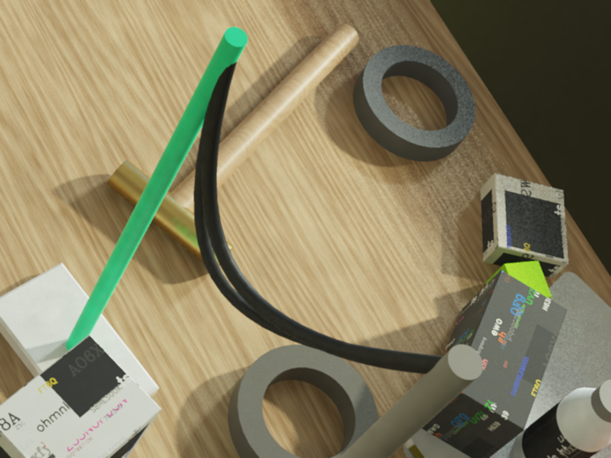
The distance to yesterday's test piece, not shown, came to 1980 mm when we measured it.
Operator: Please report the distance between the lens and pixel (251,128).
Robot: 1201 mm
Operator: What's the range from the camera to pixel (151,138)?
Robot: 1190 mm
